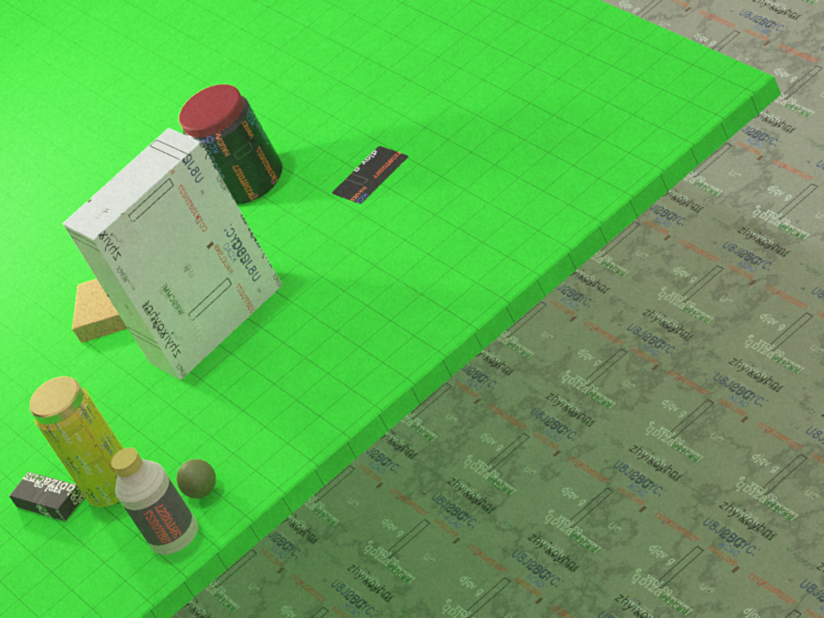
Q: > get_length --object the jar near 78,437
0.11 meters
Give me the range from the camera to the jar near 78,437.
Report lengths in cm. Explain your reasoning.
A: Physical span ~ 11.0 cm (as stated)
Edge pixels: (44, 382), (114, 488)
Apparent span = sqrt((114 - 44)**2 + (488 - 382)**2) = 127 px
Focal length ~ 2890 px
Depth = focal length * physical span / apparent span = 2890 * 11.0 / 127 = 250.3 cm
